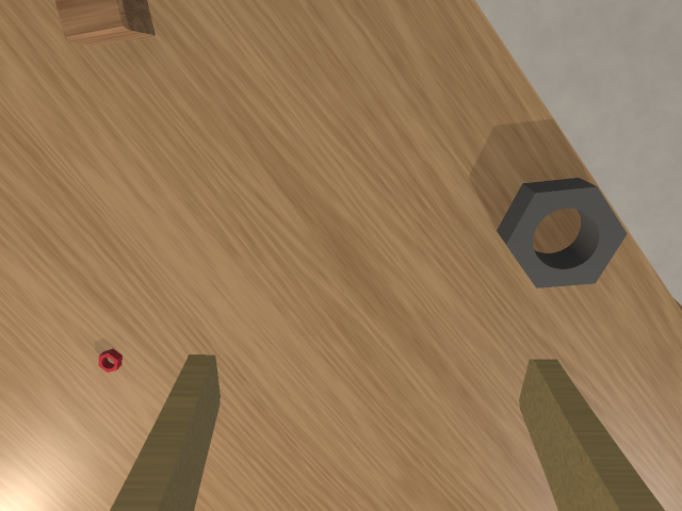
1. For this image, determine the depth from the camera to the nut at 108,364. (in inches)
10.2
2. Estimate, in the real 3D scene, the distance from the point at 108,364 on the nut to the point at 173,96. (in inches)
5.3
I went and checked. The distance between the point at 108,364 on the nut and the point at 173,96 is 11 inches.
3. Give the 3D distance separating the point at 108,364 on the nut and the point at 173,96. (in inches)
11
